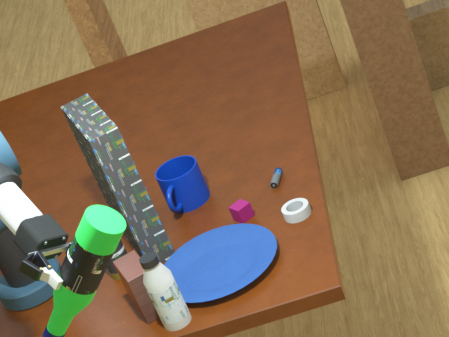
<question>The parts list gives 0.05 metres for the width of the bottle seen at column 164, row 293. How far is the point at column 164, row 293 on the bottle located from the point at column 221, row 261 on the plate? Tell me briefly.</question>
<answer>It comes to 0.2 metres.</answer>
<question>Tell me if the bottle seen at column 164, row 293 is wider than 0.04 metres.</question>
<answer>Yes</answer>
